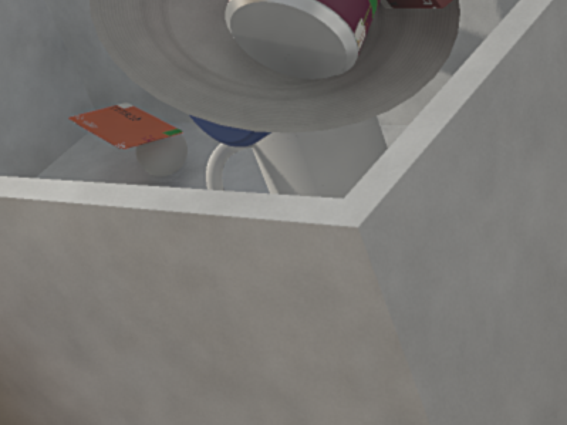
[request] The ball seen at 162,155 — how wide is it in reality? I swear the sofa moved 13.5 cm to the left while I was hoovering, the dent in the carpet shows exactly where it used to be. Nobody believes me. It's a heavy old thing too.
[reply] About 3.6 cm.
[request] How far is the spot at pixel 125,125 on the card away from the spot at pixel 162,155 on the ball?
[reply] About 3.9 cm.
